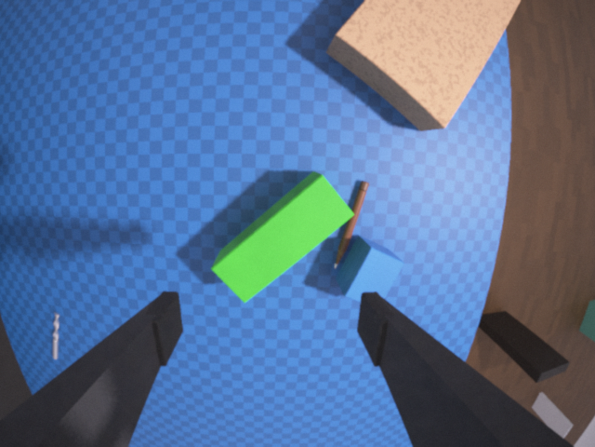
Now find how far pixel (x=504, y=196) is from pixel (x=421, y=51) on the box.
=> 191 mm
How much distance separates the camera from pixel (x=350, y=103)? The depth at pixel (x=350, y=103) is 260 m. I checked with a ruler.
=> That 260 m doesn't fit this picture. I'd estimate 261 mm.
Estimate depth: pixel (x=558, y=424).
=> 1418 mm
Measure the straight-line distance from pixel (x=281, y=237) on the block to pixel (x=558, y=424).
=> 2882 mm
